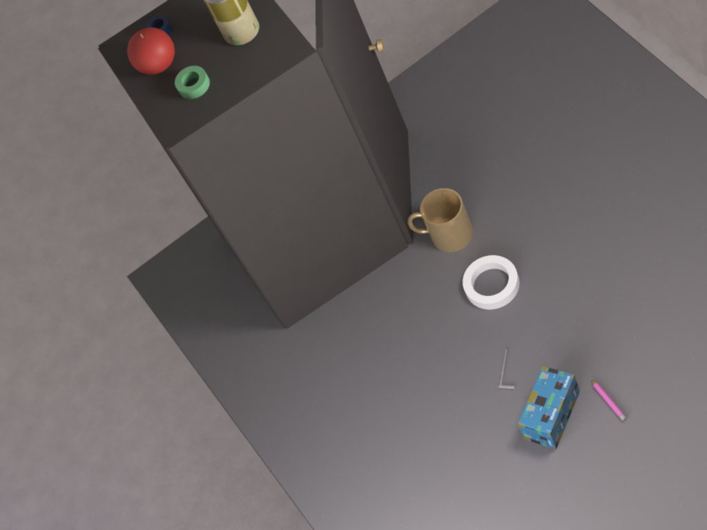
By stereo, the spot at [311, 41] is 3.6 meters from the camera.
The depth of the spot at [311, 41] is 3.6 meters.
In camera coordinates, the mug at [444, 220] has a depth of 2.5 meters.
